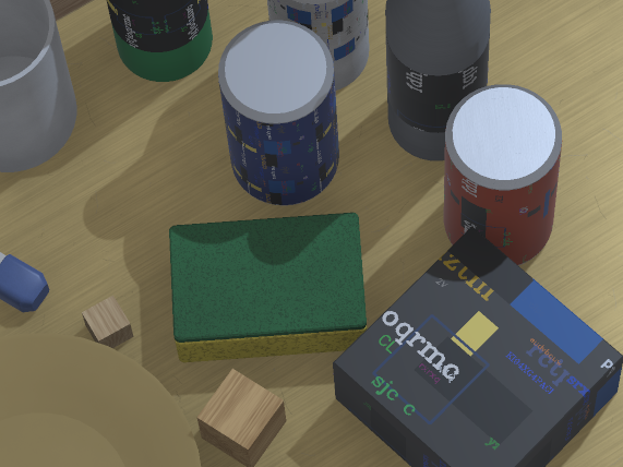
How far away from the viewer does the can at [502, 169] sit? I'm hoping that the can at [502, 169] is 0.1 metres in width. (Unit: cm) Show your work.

Real size: about 6.5 cm
Endpoints: (445, 167), (557, 179)
Apparent size = sqrt((557 - 445)^2 + (179 - 167)^2) = 113 px
Focal length: about 2720 px
Depth = focal length * real size / apparent size = 2720 * 6.5 / 113 = 156.5 cm
